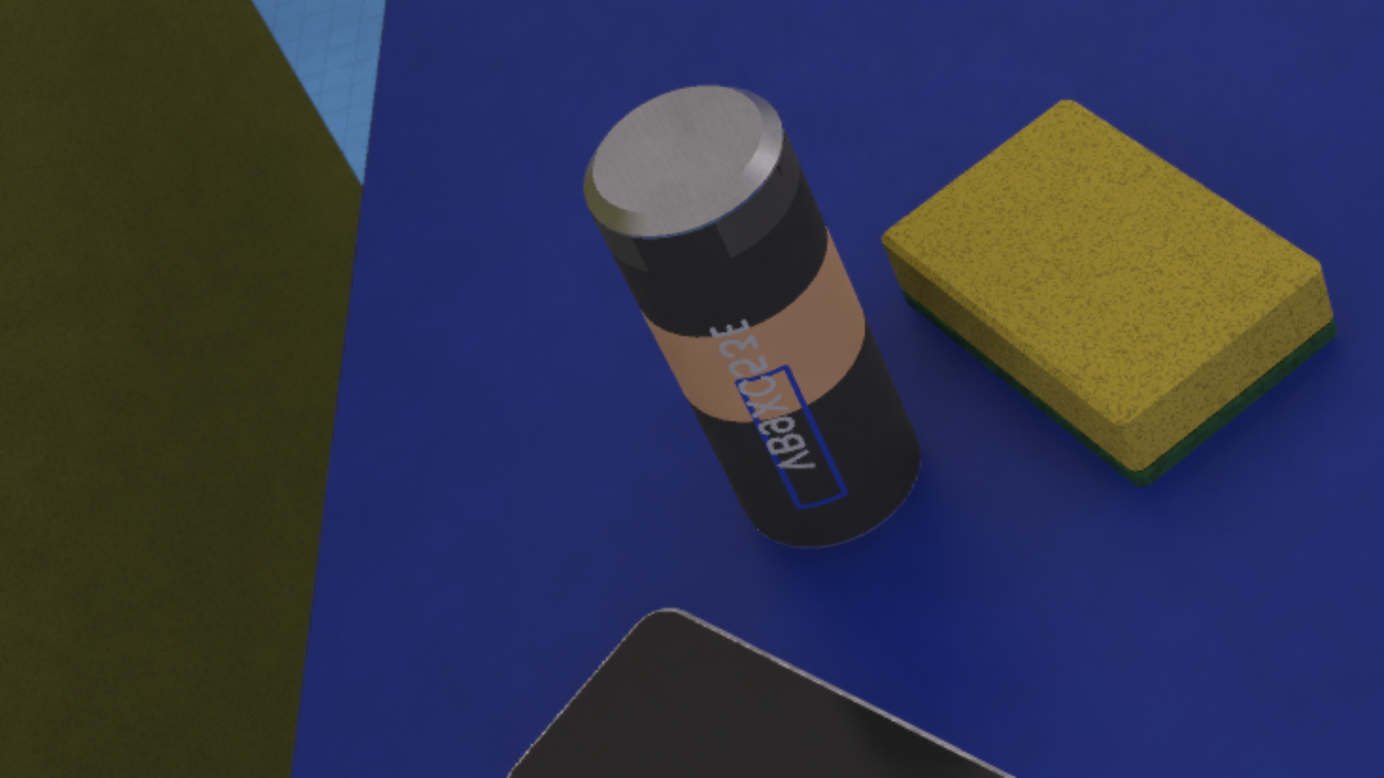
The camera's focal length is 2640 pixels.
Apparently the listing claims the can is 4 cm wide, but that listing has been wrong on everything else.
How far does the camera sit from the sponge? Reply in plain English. The scene depth at the sponge is 73 cm.
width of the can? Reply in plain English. In reality, the can is 5 cm wide.
